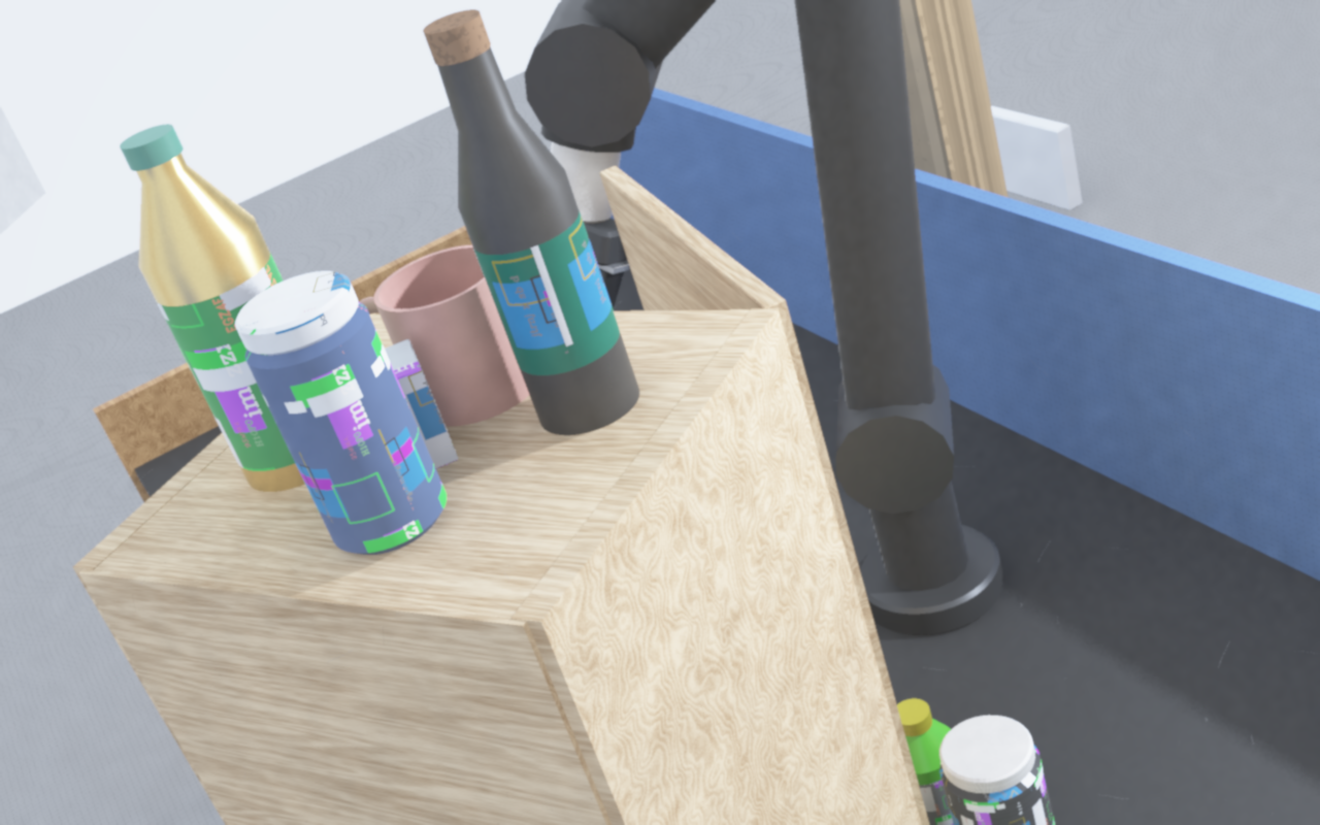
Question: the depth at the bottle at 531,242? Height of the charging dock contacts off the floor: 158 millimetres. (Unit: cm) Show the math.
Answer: Physical size ≈ 5.8 cm
Opposite edges: (471, 241), (576, 202)
Size in the image = √((576 − 471)² + (241 − 202)²) = 112 px
Focal length ≈ 1560 px
Distance = focal length × physical size / size in the image = 1560 × 5.8 / 112 = 80.8 cm
